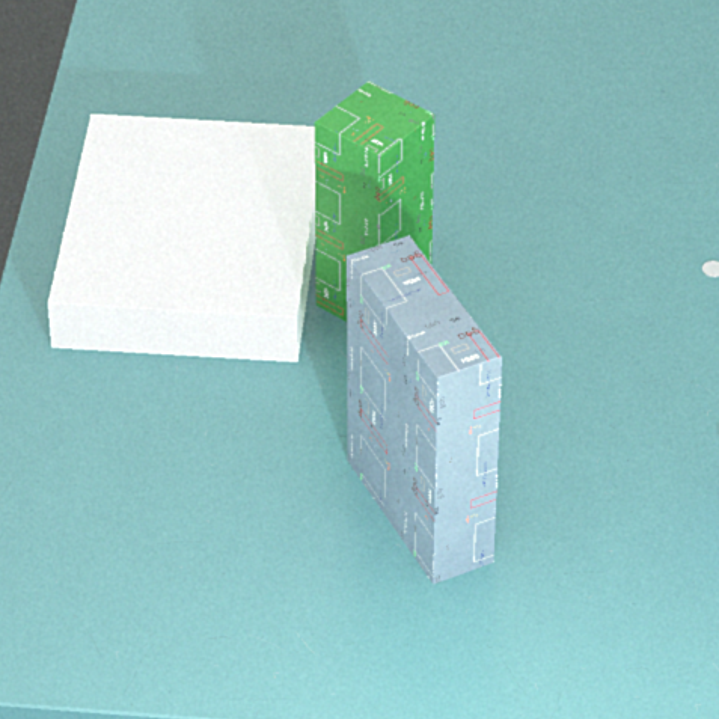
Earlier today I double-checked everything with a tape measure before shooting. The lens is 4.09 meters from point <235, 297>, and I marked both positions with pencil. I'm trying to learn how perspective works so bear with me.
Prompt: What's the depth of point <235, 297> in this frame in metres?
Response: 4.09

